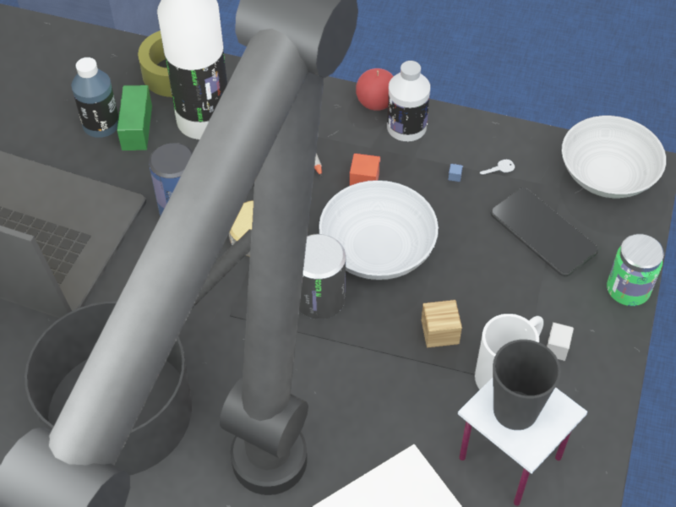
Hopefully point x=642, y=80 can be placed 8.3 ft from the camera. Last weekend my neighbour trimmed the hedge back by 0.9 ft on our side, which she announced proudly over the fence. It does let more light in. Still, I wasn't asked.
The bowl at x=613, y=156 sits 5.8 ft from the camera.
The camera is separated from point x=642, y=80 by 9.8 ft.
